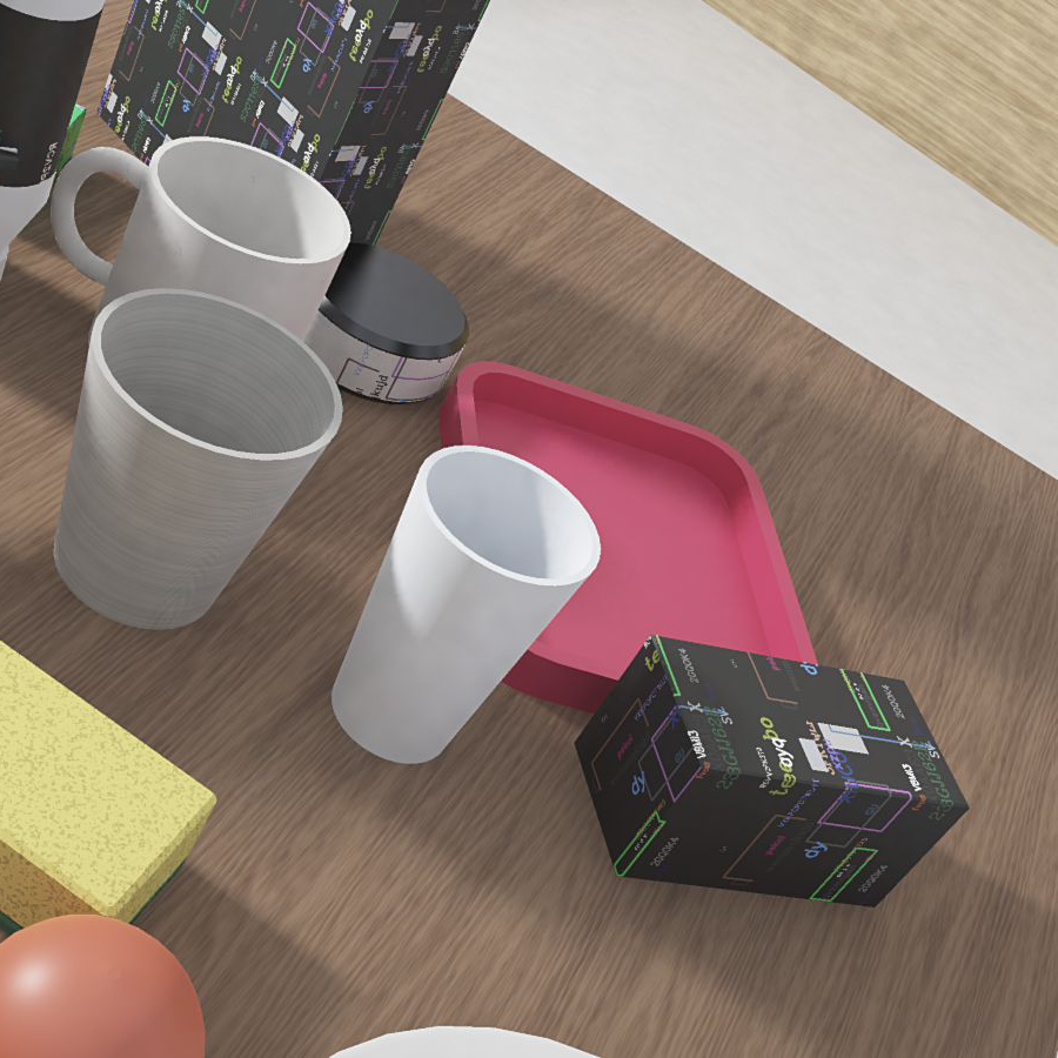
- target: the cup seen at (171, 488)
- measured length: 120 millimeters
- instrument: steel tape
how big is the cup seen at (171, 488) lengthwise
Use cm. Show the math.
Actual size = 12.0 cm (as stated)
Answer: 12.0 cm
